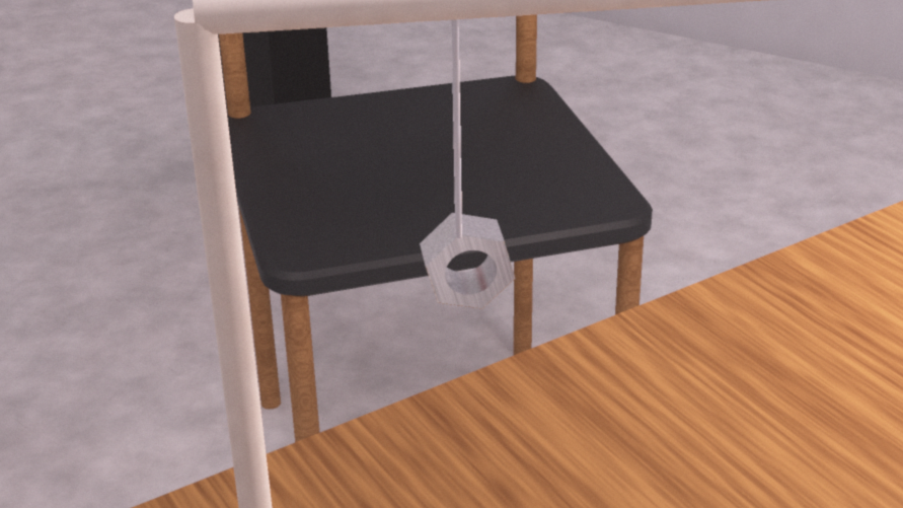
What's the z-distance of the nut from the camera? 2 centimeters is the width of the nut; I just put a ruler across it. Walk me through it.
Actual span ≈ 2.0 cm (from the question)
Opposite edges: (428, 274), (506, 248)
Apparent span = sqrt((506 - 428)^2 + (274 - 248)^2) = 82 px
Focal length ≈ 1320 px
Distance from the camera = focal length * actual span / apparent span = 1320 * 2.0 / 82 = 32.2 cm
